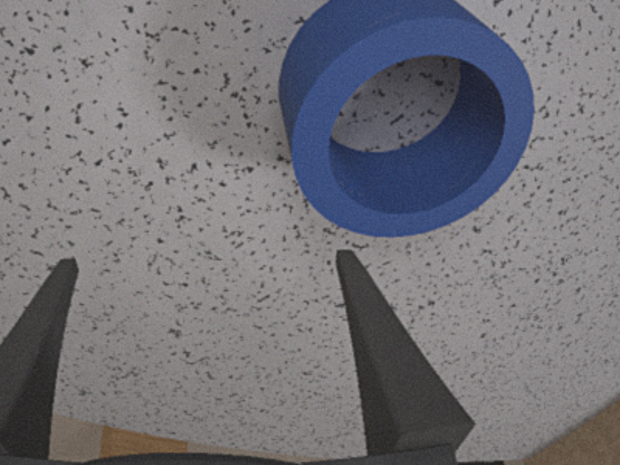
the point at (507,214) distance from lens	12 inches
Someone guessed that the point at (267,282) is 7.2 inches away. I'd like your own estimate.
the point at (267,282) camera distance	12.4 inches
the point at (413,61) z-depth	8.7 inches
